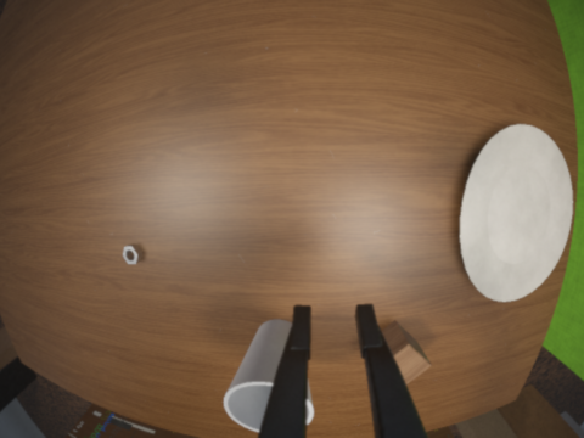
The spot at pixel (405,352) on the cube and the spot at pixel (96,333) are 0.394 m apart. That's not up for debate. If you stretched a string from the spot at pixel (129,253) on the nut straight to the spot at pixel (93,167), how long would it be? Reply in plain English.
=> Straight line: 0.109 m.
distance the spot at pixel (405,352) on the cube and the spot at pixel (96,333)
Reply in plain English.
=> 0.394 m
